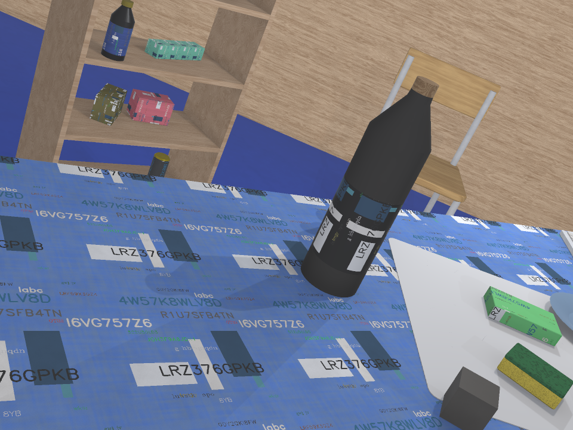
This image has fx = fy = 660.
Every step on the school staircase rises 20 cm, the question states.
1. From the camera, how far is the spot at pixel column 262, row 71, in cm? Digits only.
384
